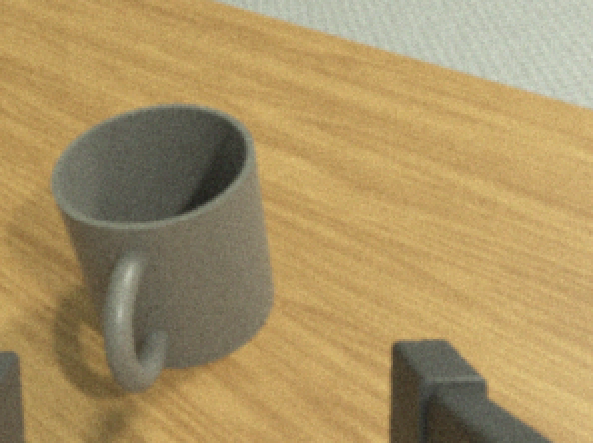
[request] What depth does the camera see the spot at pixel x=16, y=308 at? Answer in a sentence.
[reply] The camera is 347 mm from the spot at pixel x=16, y=308.
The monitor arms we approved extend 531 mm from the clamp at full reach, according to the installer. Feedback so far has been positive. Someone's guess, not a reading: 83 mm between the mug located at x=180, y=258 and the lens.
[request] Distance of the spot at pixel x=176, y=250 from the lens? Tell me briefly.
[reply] Around 273 mm.
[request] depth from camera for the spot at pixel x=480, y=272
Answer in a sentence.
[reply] The spot at pixel x=480, y=272 sits about 344 mm away.
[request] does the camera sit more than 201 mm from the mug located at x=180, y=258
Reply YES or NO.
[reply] YES
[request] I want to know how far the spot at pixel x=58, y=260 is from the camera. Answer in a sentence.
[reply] I'd say 369 mm.
